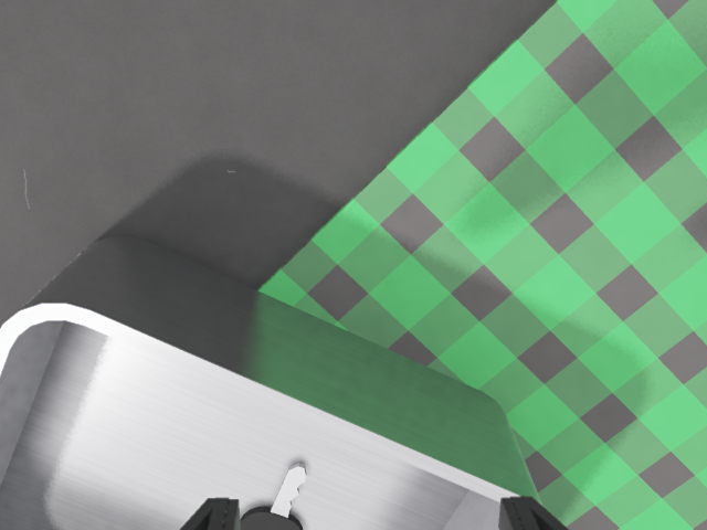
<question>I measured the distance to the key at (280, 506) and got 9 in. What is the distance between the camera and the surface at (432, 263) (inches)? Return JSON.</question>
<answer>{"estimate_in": 8.1}</answer>
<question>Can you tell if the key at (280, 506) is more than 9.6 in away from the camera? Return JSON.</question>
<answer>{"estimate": false}</answer>
